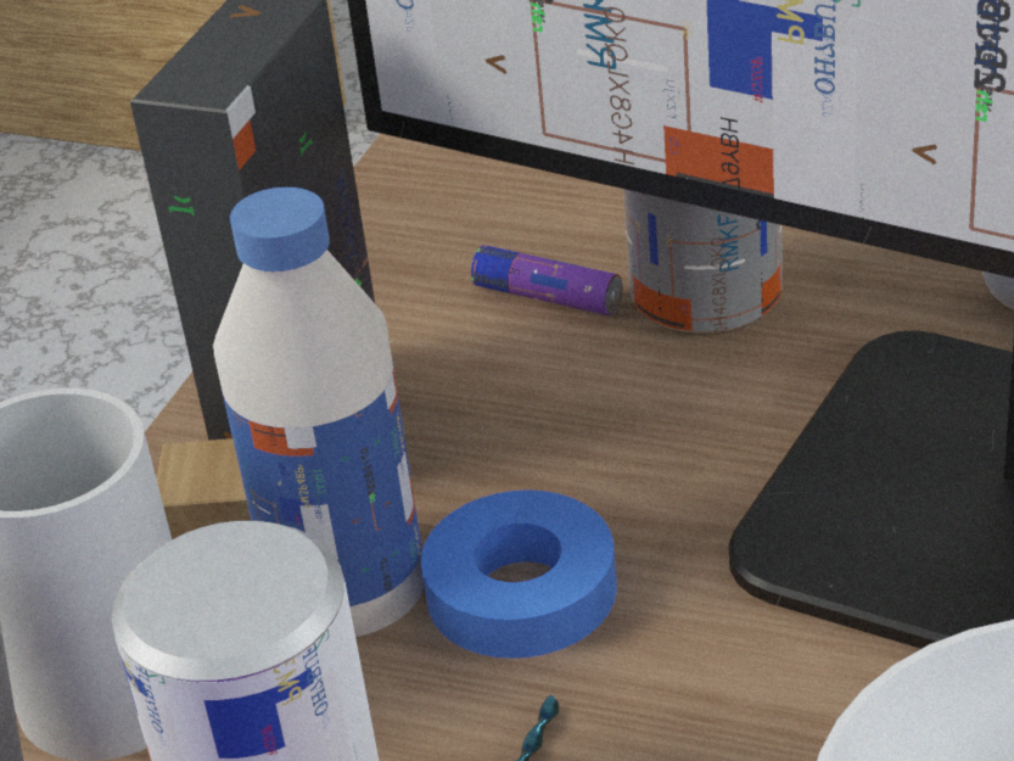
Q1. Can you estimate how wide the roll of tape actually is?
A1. About 6.9 centimetres.

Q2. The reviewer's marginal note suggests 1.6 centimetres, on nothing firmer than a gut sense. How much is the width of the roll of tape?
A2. About 6.9 centimetres.

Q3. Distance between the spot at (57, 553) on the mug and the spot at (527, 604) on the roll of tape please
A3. About 16.5 centimetres.

